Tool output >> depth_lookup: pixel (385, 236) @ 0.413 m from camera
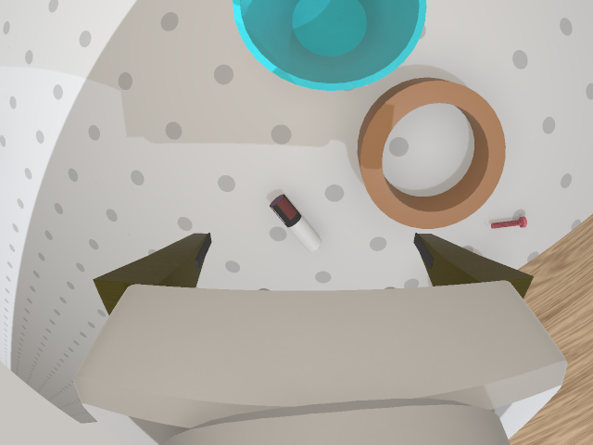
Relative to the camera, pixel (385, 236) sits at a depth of 0.413 m.
